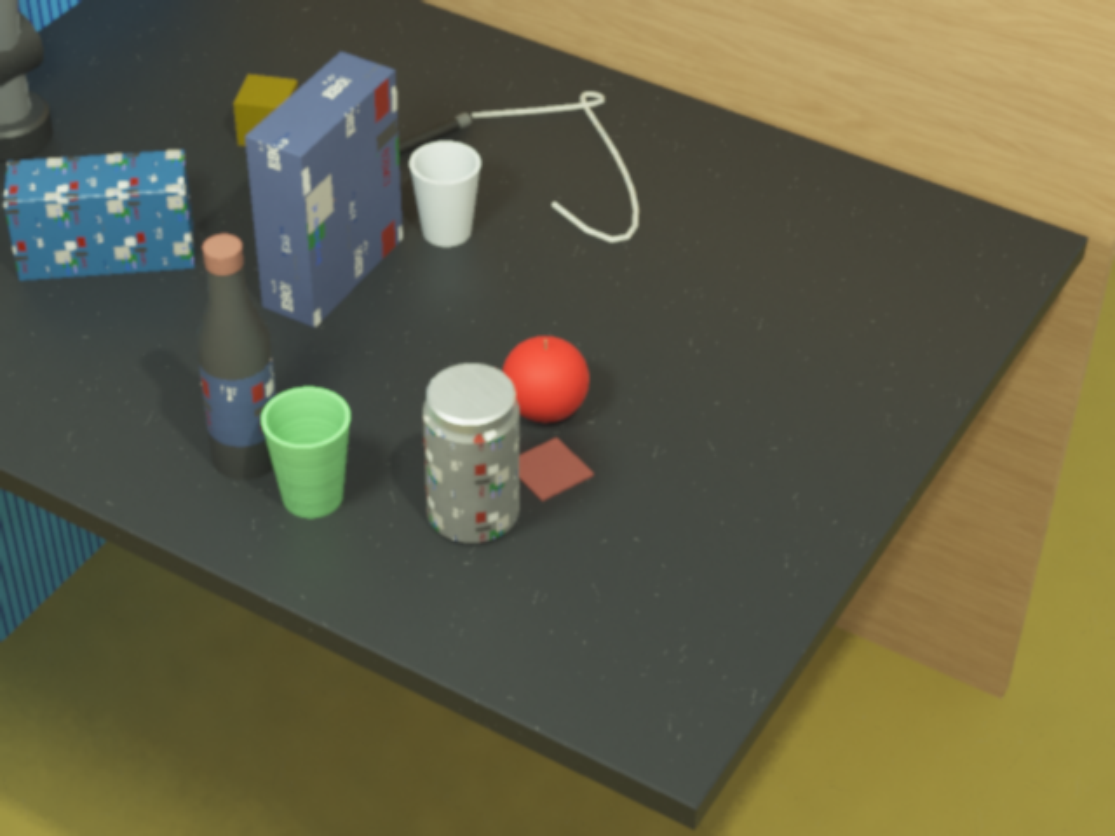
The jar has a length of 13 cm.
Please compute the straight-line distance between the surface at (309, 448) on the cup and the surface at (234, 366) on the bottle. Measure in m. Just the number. 0.08
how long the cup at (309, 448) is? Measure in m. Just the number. 0.09
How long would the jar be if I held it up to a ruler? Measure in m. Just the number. 0.13
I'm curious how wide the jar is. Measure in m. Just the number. 0.06
